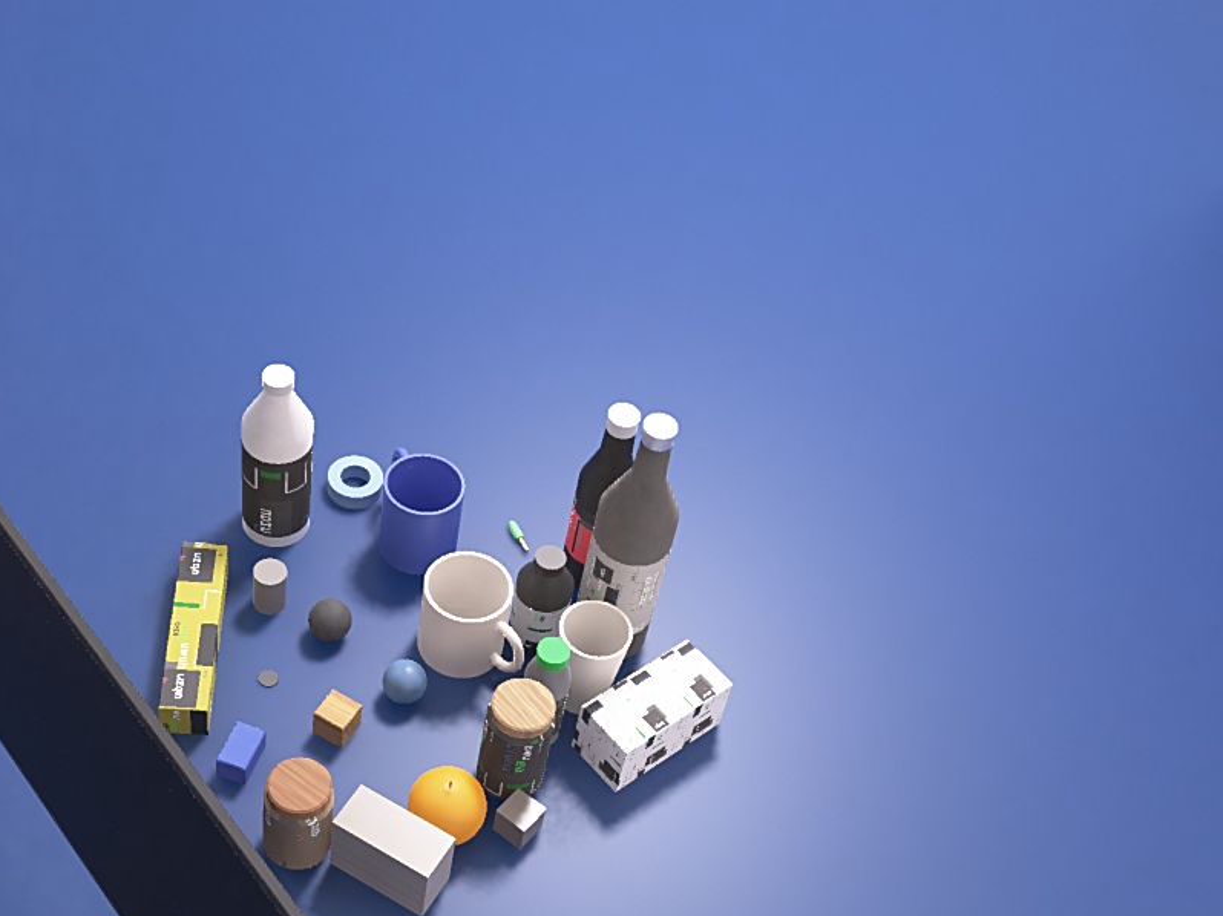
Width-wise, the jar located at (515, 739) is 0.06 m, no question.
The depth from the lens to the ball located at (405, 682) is 1.71 m.
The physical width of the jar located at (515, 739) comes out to 0.06 m.
